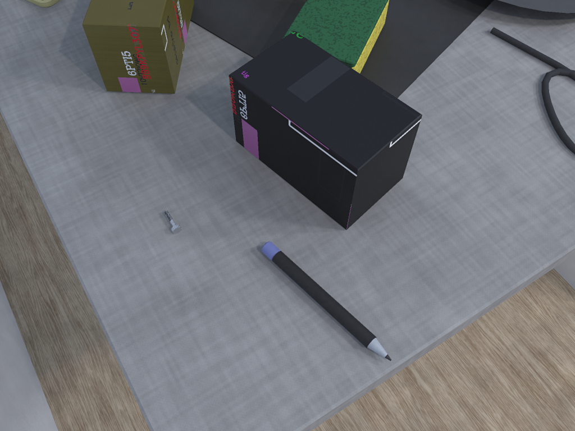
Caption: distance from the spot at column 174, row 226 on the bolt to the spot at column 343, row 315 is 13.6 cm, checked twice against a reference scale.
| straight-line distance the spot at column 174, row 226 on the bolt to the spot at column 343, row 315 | 13.6 cm |
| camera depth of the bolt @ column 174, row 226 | 39.7 cm |
